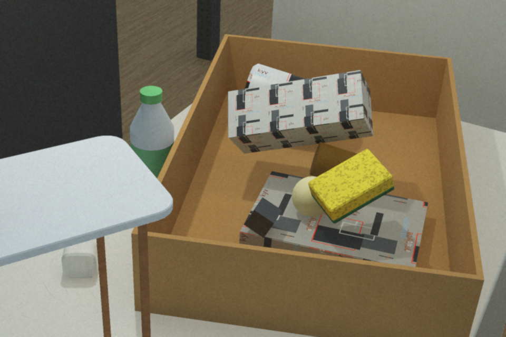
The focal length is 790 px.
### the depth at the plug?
The scene depth at the plug is 999 millimetres.

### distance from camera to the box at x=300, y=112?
The box at x=300, y=112 is at a depth of 1115 millimetres.

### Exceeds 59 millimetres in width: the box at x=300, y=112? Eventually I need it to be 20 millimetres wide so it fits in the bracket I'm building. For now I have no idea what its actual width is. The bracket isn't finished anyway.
Yes

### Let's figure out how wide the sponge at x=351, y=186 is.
The physical width of the sponge at x=351, y=186 comes out to 67 millimetres.

